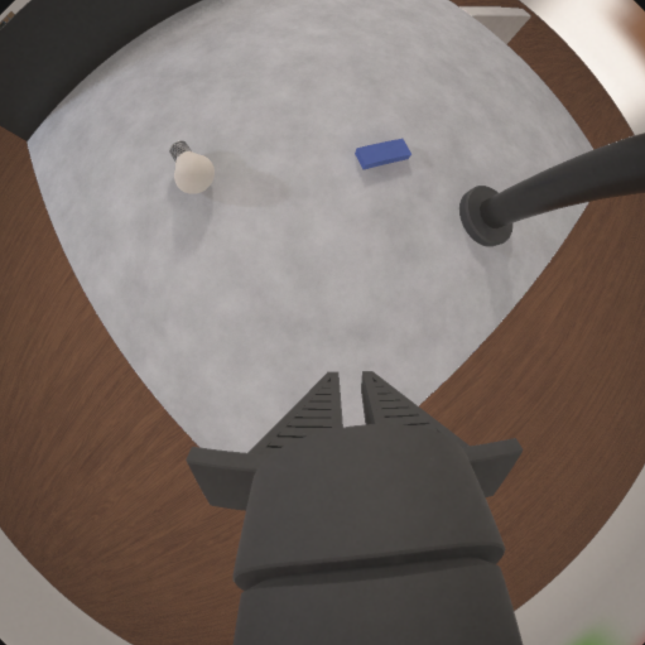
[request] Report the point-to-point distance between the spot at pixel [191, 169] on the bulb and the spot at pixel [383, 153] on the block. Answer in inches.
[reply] Roughly 9.4 in.
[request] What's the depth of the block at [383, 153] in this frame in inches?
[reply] Roughly 12.4 in.
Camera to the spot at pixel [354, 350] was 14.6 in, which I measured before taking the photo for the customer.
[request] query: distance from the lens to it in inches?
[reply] 14.6 in.
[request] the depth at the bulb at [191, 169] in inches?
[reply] Roughly 11.4 in.
